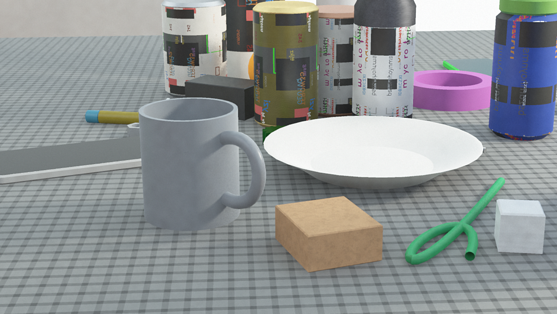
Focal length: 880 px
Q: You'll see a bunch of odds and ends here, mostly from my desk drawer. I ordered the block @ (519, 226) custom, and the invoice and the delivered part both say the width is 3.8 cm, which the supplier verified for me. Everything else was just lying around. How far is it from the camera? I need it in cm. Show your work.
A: True span ≈ 3.8 cm (your figure)
Opposite edges: (495, 225), (544, 227)
Span in the image = √((544 - 495)² + (227 - 225)²) = 49 px
Distance from the camera = focal length × true span / span in the image = 880 × 3.8 / 49 = 68.2 cm
